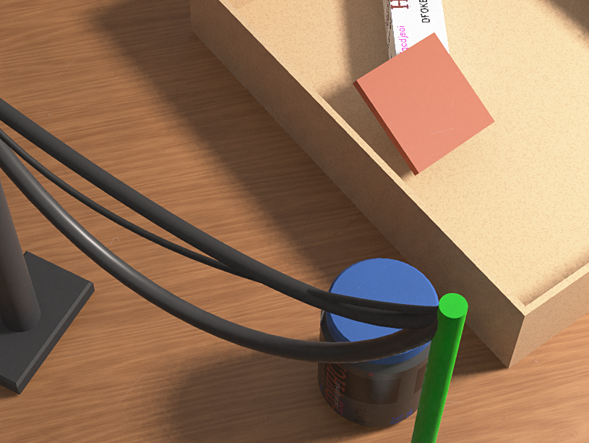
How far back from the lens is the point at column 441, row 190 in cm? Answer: 100.1 cm from the camera.
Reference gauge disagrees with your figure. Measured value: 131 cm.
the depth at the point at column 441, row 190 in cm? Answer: That's 131 cm.
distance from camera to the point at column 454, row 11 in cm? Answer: Depth: 144.9 cm.
